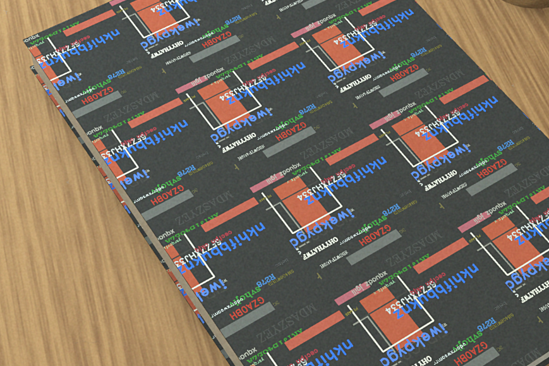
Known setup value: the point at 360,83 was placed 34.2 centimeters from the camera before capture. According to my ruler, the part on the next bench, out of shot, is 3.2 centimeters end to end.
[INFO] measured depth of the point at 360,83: 34.2 centimeters
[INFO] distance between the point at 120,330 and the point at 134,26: 10.7 centimeters
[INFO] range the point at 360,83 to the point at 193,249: 8.2 centimeters
